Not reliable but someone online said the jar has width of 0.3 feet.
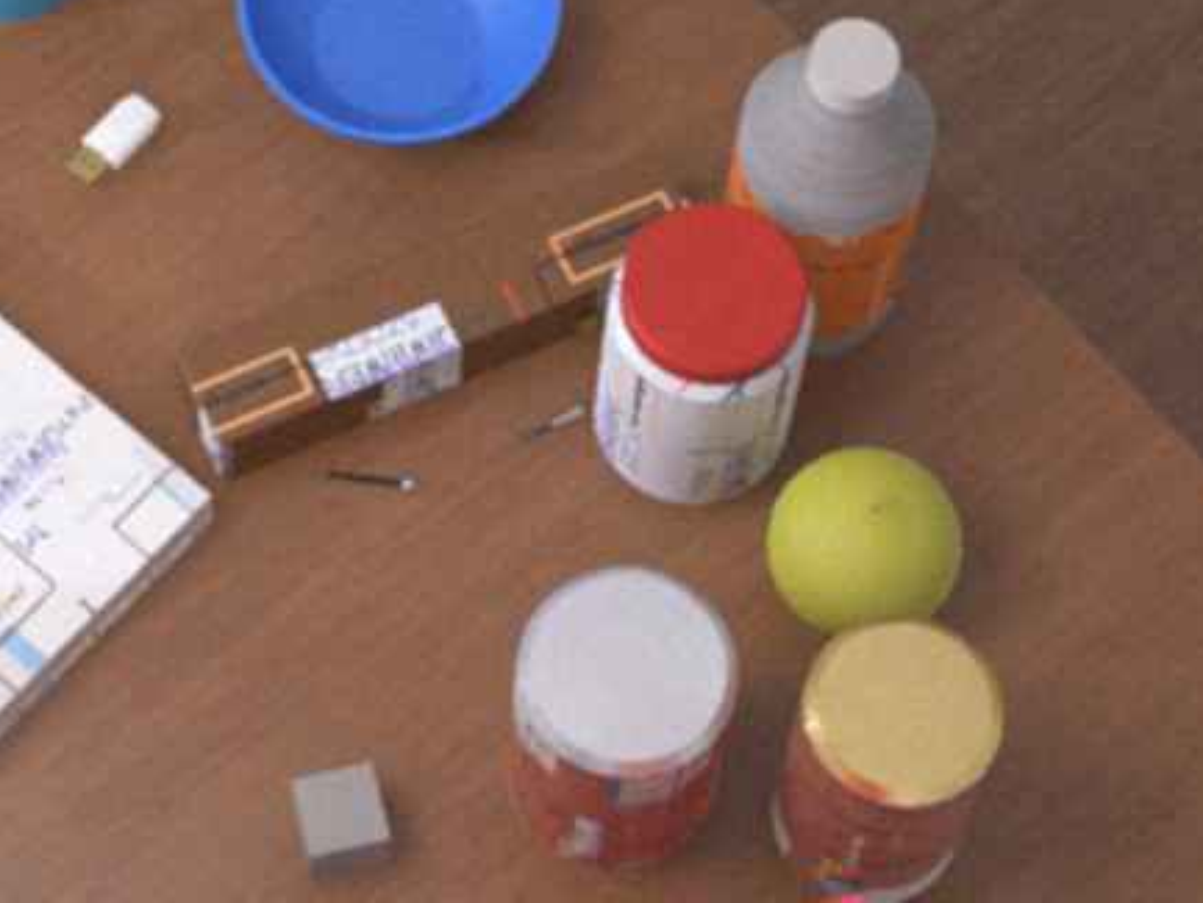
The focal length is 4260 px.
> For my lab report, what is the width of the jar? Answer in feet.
Roughly 0.2 feet.
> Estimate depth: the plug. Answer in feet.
Somewhere near 5.3 feet.
